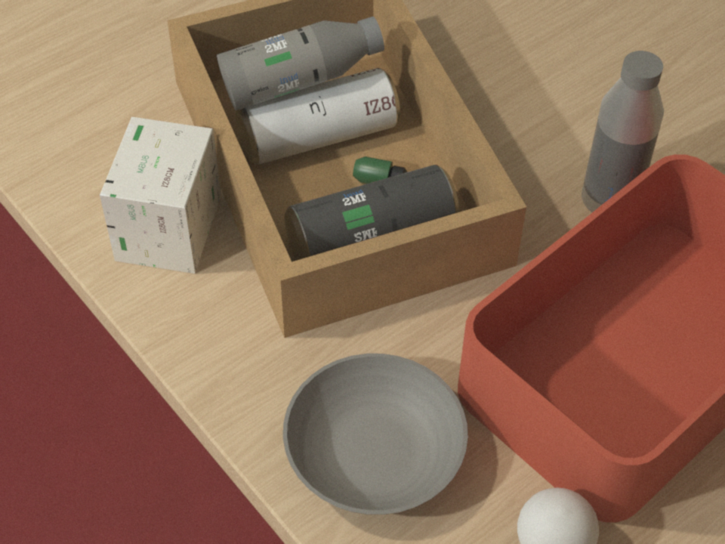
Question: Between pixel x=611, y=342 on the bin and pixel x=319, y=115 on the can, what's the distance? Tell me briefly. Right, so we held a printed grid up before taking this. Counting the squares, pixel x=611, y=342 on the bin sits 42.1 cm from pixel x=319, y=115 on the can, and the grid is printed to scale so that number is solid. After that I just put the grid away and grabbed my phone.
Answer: Going straight from pixel x=611, y=342 on the bin to pixel x=319, y=115 on the can covers 42.1 cm.

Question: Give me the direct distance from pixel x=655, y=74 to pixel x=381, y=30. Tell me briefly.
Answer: The straight-line distance between pixel x=655, y=74 and pixel x=381, y=30 is 40.7 cm.

